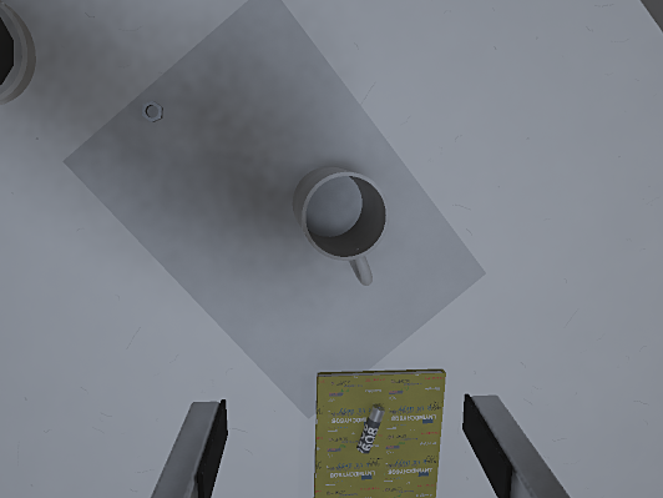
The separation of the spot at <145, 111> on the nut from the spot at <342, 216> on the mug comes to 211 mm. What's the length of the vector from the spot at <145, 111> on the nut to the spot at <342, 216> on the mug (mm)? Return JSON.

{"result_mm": 211}

